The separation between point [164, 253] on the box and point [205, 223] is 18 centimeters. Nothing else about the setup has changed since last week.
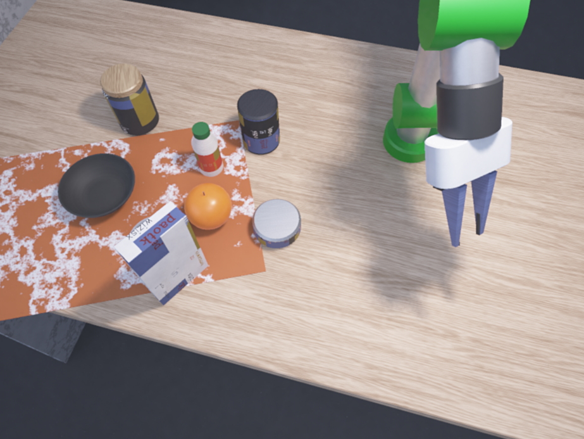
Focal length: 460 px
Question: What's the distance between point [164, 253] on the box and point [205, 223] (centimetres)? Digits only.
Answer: 18

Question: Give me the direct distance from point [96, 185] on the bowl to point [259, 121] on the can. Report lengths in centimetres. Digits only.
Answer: 44.5

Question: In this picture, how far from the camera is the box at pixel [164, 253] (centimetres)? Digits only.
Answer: 87

